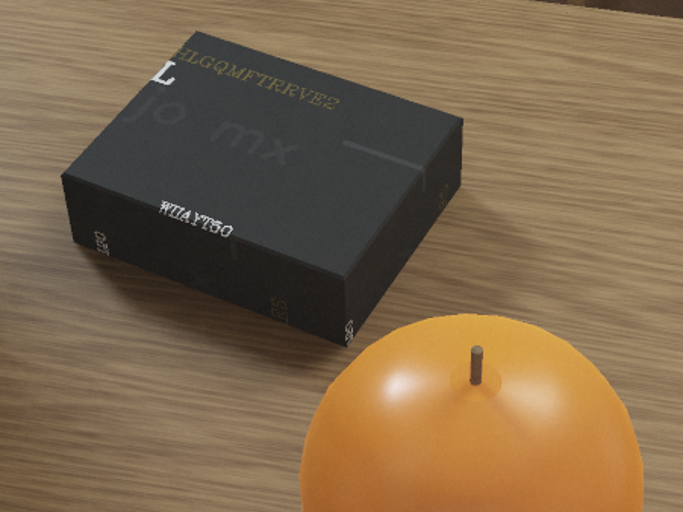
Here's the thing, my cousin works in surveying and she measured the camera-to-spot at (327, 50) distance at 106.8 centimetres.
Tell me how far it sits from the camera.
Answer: 106.8 centimetres
